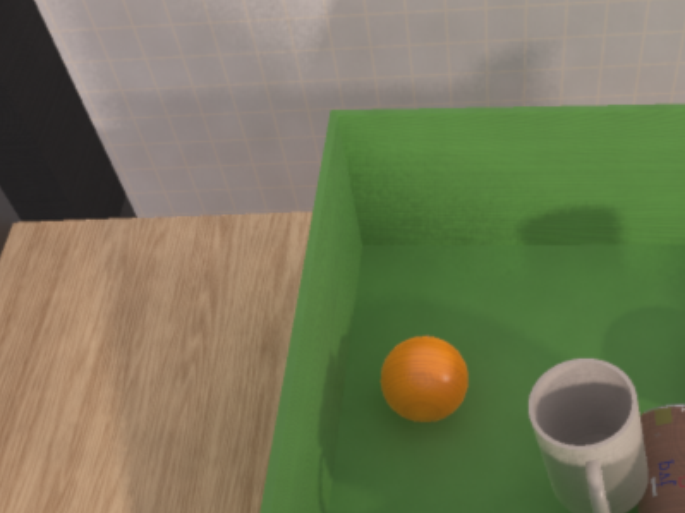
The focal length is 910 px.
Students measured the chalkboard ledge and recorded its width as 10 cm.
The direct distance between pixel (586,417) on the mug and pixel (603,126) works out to 24 cm.
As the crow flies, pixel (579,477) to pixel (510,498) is 12 cm.
